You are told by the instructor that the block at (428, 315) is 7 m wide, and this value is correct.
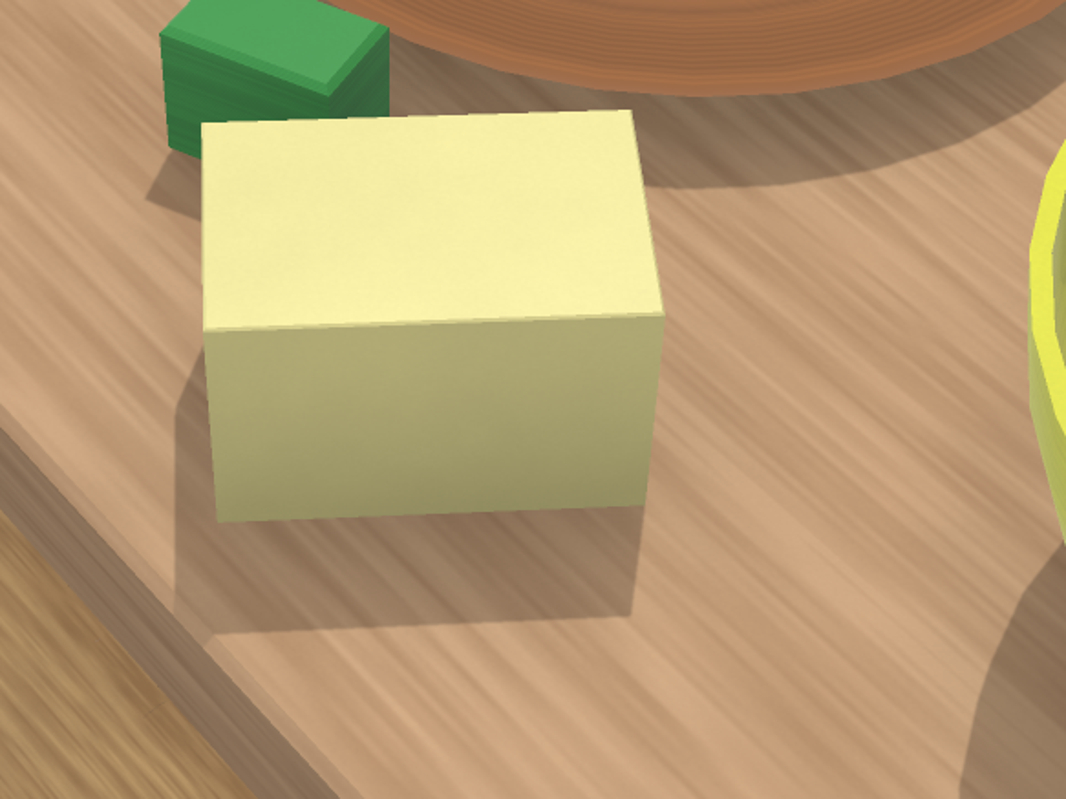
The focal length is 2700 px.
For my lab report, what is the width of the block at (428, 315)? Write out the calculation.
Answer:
7 m can't be right, so I'll go by the picture.
Distance from the camera ≈ 39.4 cm
Edge pixels: (203, 323), (663, 304)
Span in the image = sqrt((663 - 203)^2 + (323 - 304)^2) = 460 px
Physical span = distance from the camera * span in the image / focal length = 39.4 * 460 / 2700 = 6.7 cm
